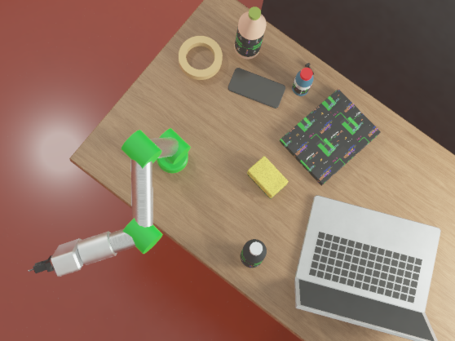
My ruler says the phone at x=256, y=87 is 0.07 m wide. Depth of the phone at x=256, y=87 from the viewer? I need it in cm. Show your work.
Real size = 7.0 cm (from the question)
Edge pixels: (252, 99), (261, 76)
Size in the image = √((261 - 252)² + (99 - 76)²) = 25 px
Focal length ≈ 890 px
Depth = focal length · real size / size in the image = 890 · 7.0 / 25 = 249.2 cm
